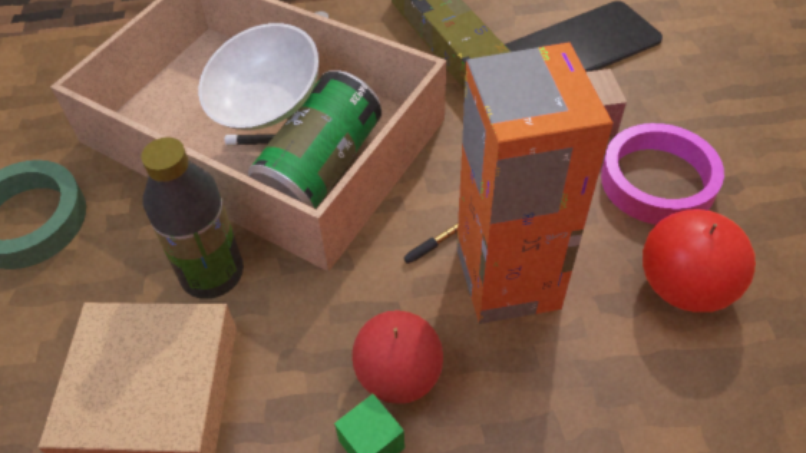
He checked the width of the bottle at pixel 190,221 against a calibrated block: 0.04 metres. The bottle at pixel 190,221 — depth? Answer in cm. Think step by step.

Actual size: about 4.0 cm (as stated)
Edges: (156, 232), (221, 202)
Size in pixels = sqrt((221 - 156)^2 + (232 - 202)^2) = 72 px
Focal length: about 750 px
Depth = focal length * actual size / size in pixels = 750 * 4.0 / 72 = 41.7 cm
